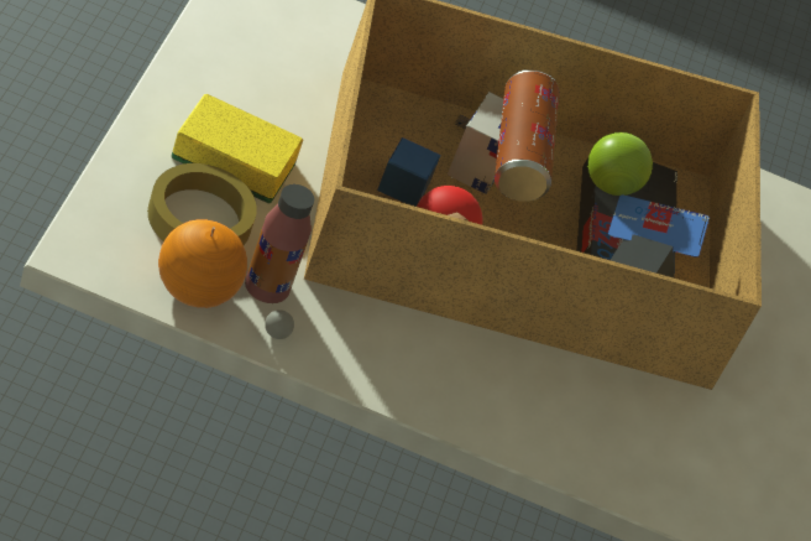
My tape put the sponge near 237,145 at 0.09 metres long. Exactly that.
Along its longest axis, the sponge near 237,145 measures 0.09 metres.
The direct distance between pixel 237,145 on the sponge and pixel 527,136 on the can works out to 0.22 metres.
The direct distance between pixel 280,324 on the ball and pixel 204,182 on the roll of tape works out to 0.15 metres.
